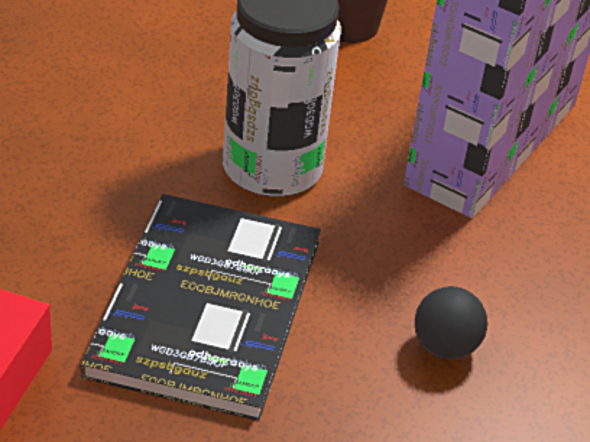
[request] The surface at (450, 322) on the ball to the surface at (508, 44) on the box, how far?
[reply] 19.1 cm
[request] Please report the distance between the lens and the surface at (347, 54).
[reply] 118.6 cm
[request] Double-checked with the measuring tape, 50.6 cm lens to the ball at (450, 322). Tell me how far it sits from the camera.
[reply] 50.6 cm
